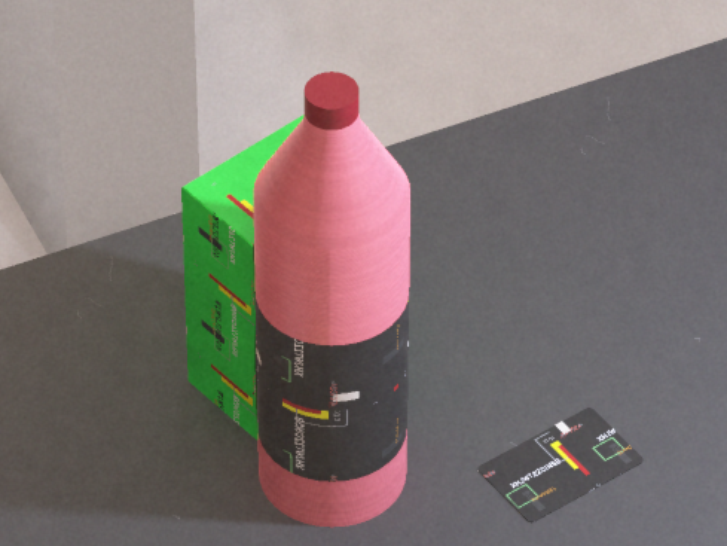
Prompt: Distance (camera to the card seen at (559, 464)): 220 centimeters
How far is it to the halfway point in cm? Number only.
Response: 110

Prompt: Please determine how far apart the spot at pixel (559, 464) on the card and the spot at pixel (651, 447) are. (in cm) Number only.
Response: 5

